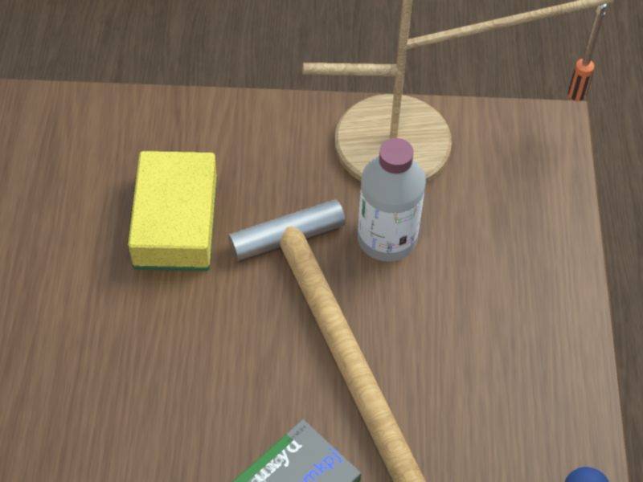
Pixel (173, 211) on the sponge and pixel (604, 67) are 1.592 m apart.
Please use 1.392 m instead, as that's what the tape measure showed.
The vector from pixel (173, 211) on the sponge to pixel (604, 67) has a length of 1.392 m.
